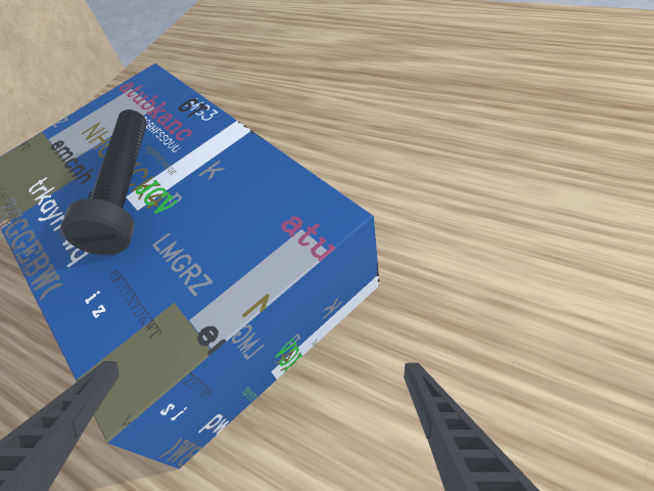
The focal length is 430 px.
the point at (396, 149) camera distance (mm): 314
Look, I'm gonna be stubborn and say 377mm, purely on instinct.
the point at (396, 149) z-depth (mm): 314
